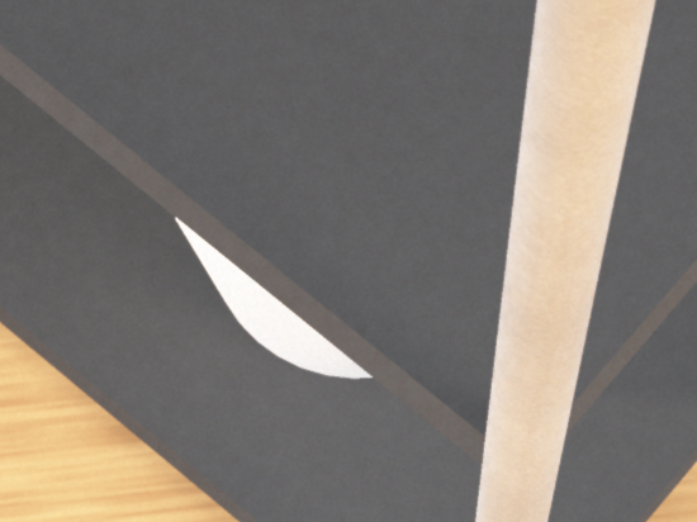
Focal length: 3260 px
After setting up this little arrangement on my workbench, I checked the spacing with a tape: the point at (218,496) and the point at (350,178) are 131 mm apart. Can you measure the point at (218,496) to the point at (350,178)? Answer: 131 mm
